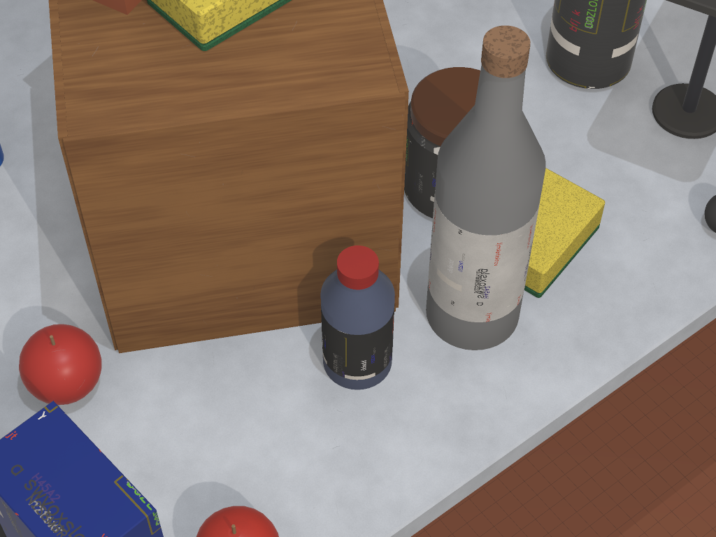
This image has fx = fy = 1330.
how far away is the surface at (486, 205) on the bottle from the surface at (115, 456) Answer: 13.4 inches.
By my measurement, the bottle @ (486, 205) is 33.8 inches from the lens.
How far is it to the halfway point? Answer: 16.9 inches.
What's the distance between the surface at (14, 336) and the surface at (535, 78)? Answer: 19.4 inches.
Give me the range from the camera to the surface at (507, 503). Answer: 60.8 inches.
